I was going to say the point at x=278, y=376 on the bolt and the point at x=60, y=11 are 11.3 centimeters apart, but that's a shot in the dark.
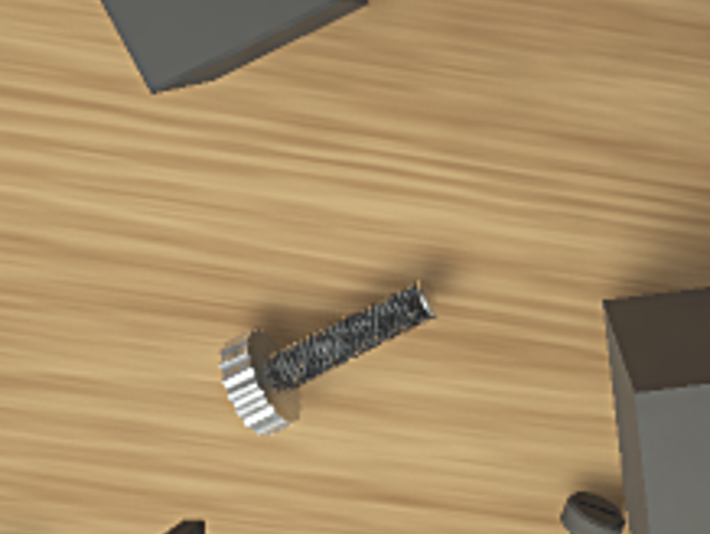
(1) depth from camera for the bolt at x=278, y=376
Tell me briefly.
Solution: Looks like 23.1 centimeters.
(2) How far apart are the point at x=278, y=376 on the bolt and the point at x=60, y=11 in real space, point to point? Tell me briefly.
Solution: I'd say 9.8 centimeters.
